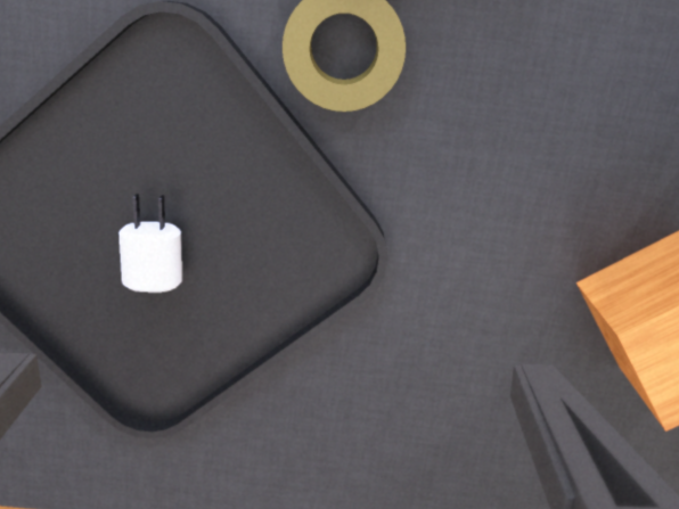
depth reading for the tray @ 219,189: 36.4cm
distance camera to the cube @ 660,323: 32.6cm
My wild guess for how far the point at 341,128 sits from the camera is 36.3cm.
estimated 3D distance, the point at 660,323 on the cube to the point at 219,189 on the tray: 22.5cm
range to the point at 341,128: 35.5cm
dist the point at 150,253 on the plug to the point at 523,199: 19.4cm
